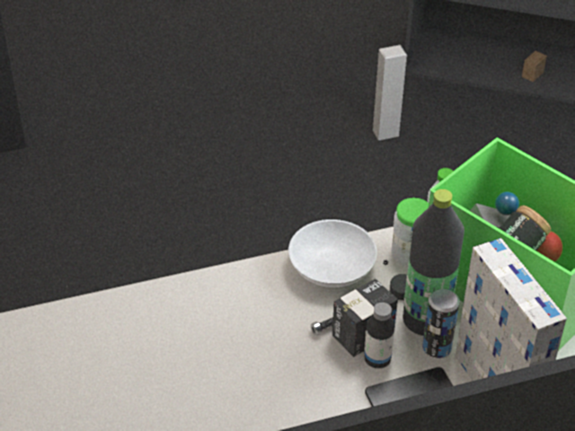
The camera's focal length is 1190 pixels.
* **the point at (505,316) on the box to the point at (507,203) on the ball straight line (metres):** 0.31
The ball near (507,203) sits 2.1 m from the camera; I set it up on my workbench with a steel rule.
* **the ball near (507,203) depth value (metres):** 2.1
